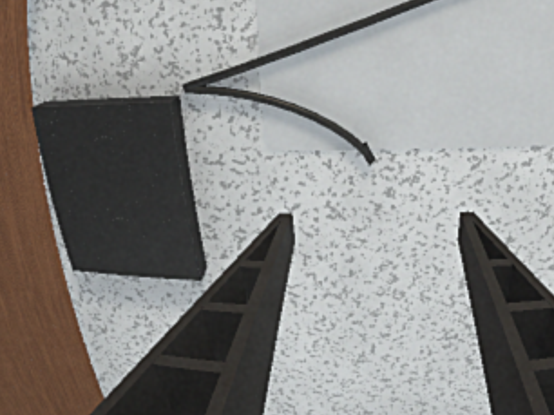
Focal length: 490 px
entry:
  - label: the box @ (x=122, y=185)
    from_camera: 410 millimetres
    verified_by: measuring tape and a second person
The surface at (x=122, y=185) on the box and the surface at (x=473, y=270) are 360 millimetres apart.
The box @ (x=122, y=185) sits 410 millimetres from the camera.
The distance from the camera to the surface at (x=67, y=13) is 373 millimetres.
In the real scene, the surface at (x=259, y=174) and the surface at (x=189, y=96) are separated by 87 millimetres, point to point.
